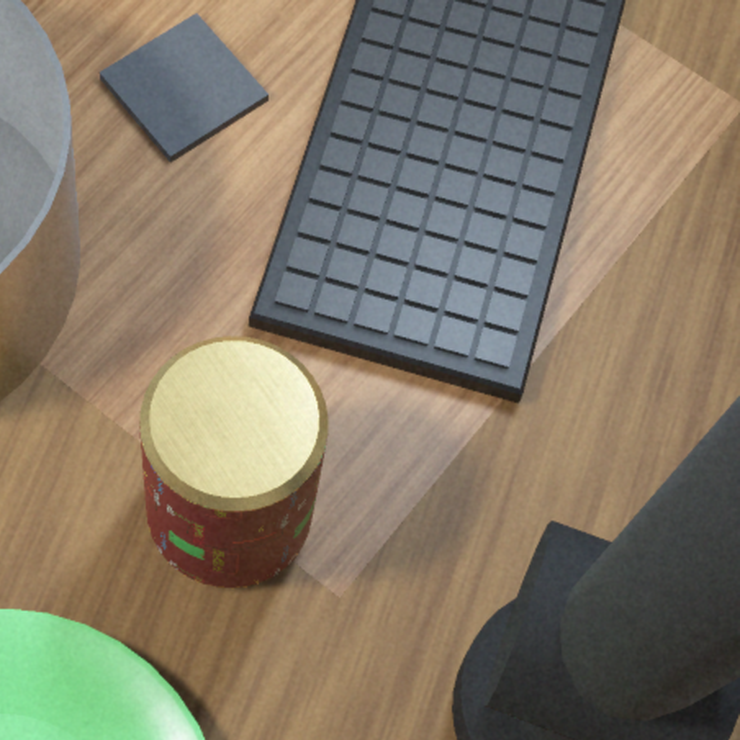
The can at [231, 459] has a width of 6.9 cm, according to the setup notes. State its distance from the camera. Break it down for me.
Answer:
True size = 6.9 cm (given)
Endpoints: (143, 461), (321, 461)
Apparent size = 321 - 143 = 178 px
Focal length ≈ 1720 px
Depth = focal length × true size / apparent size = 1720 × 6.9 / 178 = 66.7 cm
